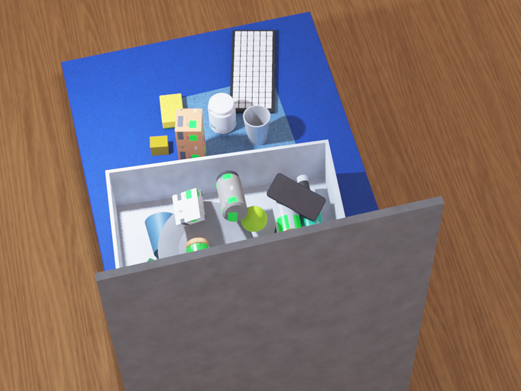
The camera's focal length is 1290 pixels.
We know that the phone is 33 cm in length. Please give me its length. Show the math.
Physical span: about 33.0 cm, as given
So the length is 33.0 cm.
